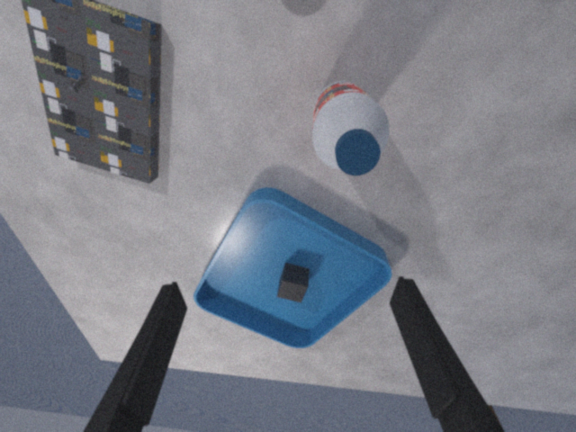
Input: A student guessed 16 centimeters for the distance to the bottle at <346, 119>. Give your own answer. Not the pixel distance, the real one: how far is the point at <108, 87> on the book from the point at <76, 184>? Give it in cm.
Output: about 19 centimeters
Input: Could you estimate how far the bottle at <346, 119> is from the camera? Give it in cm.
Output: about 19 centimeters
